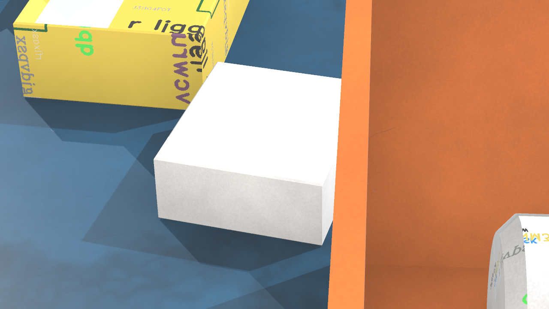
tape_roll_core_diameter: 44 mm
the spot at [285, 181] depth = 526 mm
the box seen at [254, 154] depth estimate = 539 mm
